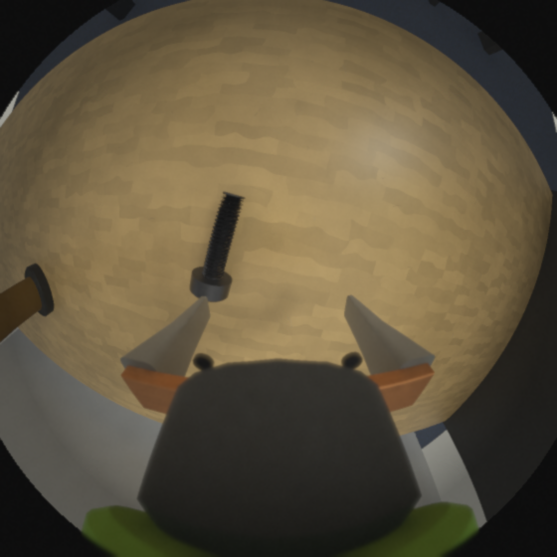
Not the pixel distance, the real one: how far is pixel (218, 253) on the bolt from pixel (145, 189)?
8.8 centimetres
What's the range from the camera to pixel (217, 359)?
18.8 centimetres
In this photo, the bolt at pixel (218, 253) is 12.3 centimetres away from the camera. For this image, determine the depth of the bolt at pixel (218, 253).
12.3 centimetres
